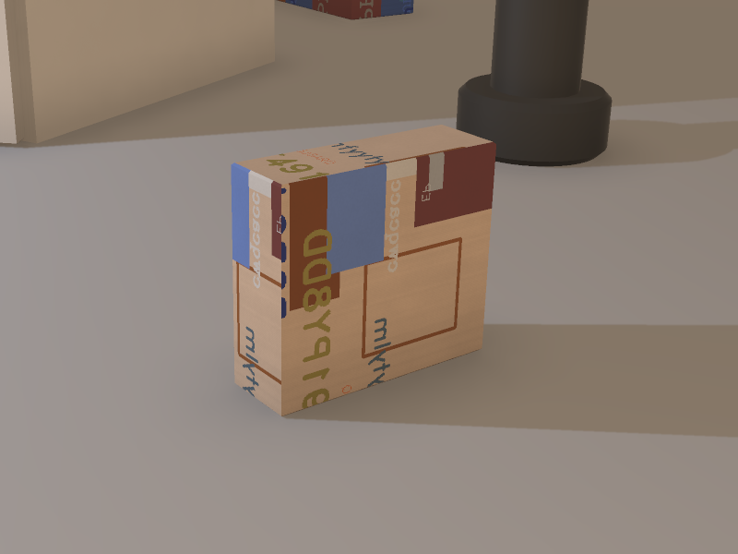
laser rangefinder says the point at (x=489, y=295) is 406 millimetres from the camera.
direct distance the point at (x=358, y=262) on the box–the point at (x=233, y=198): 38 millimetres
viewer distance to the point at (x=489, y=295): 406 millimetres
